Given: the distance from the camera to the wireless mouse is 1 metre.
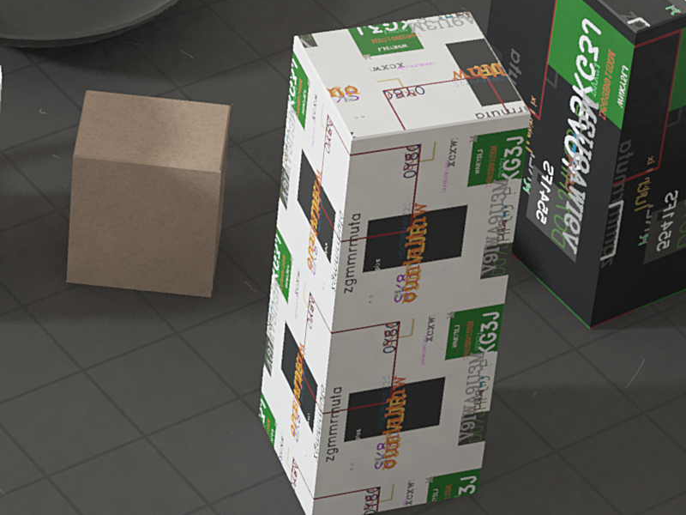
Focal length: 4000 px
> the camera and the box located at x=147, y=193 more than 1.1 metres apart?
yes
